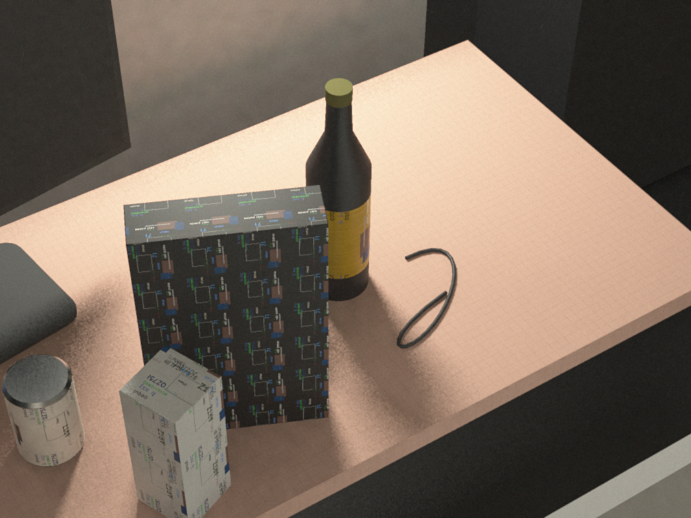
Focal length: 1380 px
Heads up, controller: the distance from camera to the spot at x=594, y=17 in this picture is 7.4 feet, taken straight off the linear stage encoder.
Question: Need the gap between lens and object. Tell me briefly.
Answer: The camera is 7.4 feet from the spot at x=594, y=17.

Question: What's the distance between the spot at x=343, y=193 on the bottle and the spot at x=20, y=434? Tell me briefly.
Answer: Straight line: 1.3 feet.

